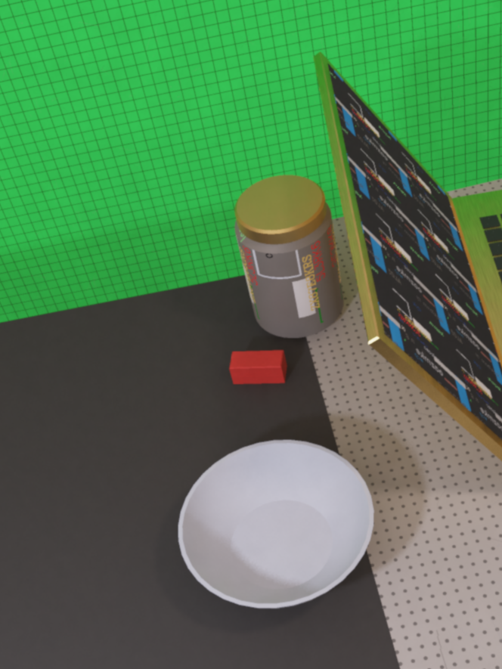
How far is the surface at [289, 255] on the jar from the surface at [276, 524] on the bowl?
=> 21 cm or so.
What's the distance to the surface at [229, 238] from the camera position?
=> About 138 cm from the camera.
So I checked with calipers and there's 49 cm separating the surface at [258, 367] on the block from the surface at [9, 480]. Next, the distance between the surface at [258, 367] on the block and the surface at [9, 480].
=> Straight line: 49 cm.
